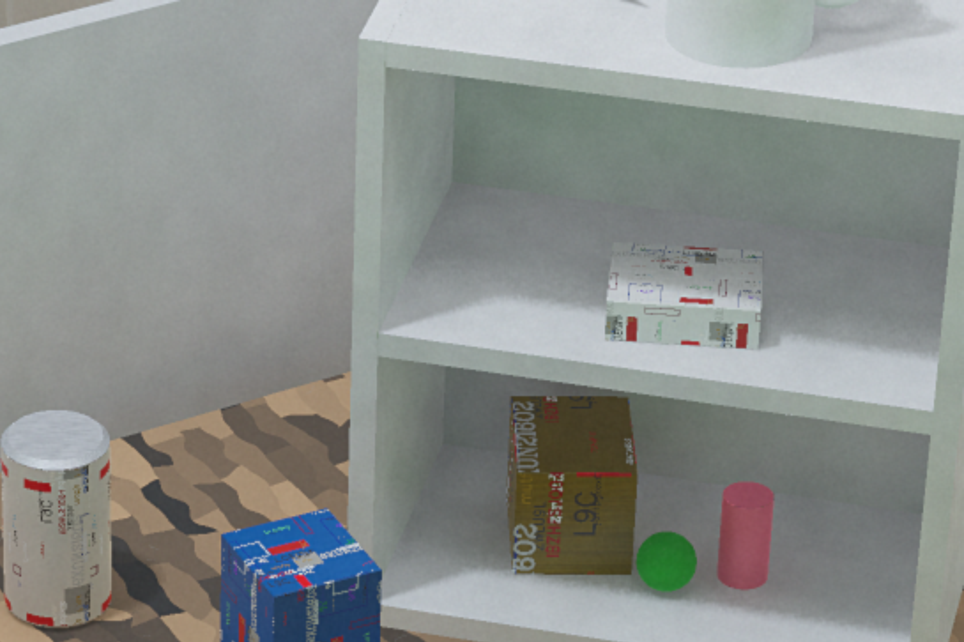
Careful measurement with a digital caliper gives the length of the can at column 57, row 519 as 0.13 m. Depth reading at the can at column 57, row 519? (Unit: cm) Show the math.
True span ~ 13.0 cm, as given
Edges: (54, 410), (59, 628)
Span in the image = sqrt((59 - 54)**2 + (628 - 410)**2) = 218 px
Focal length ~ 4830 px
Distance = focal length * true span / span in the image = 4830 * 13.0 / 218 = 288.0 cm
